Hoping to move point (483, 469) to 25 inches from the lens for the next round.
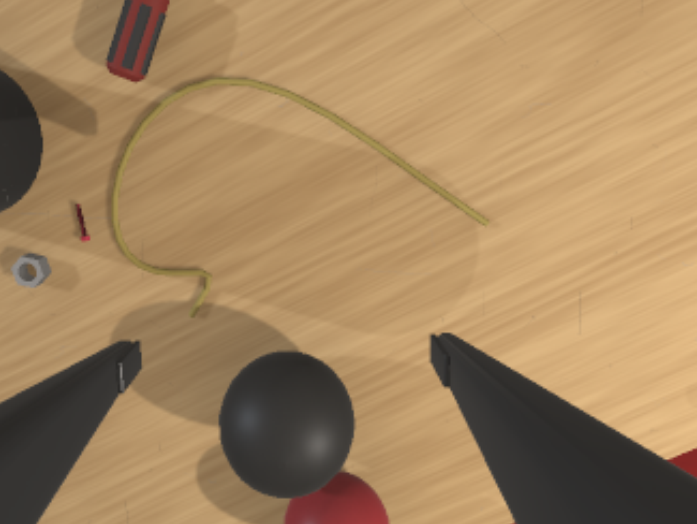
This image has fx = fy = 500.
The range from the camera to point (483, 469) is 12.1 inches.
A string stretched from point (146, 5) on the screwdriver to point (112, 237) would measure 4.8 inches.
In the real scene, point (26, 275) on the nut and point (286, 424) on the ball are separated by 6.5 inches, point to point.
